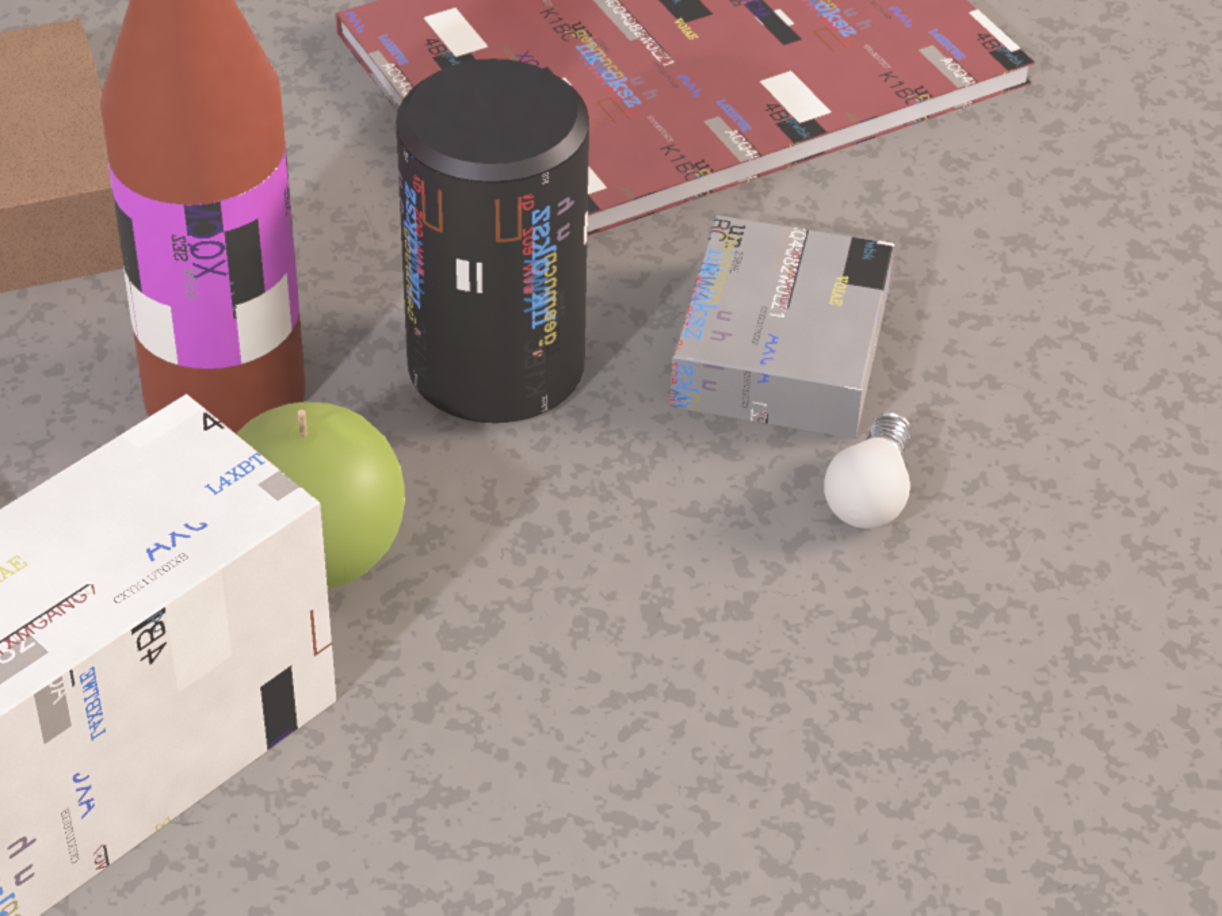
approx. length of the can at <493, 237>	13cm
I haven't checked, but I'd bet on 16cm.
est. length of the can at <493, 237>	13cm
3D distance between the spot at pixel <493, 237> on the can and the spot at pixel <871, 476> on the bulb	15cm
